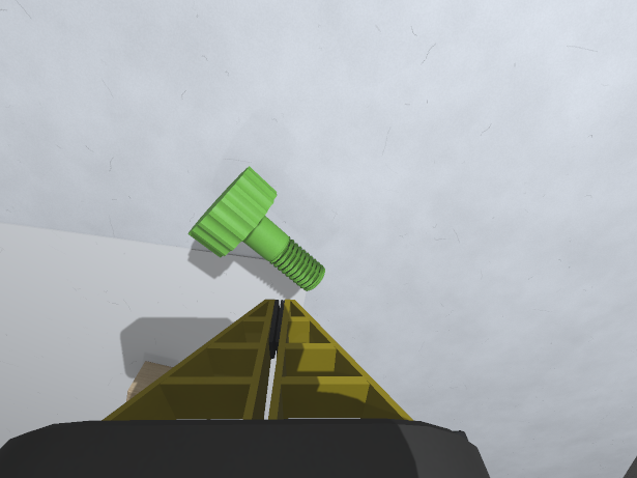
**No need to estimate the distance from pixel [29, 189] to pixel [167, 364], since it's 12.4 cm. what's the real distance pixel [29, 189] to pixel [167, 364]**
12.4 cm

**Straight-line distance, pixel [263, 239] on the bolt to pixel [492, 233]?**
10.8 cm

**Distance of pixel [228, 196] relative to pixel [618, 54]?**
14.4 cm

